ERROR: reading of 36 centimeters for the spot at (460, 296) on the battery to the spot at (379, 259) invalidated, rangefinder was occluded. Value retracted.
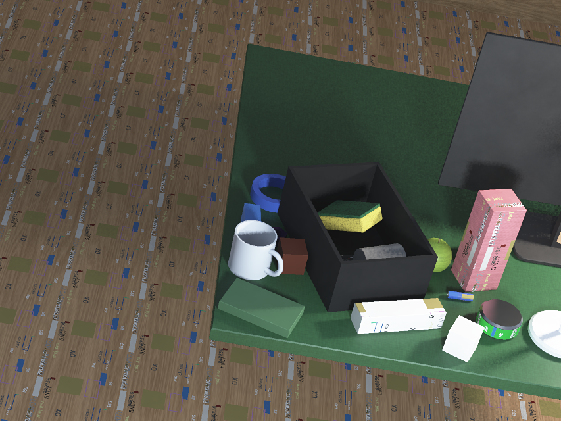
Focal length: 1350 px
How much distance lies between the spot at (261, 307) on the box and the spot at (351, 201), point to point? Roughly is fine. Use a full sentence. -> A string stretched from the spot at (261, 307) on the box to the spot at (351, 201) would measure 34 centimeters.
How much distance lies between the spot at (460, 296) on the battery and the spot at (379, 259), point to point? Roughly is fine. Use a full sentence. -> The straight-line distance between the spot at (460, 296) on the battery and the spot at (379, 259) is 23 centimeters.
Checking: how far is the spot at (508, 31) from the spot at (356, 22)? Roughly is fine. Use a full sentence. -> A straight line from the spot at (508, 31) to the spot at (356, 22) would be 62 centimeters long.
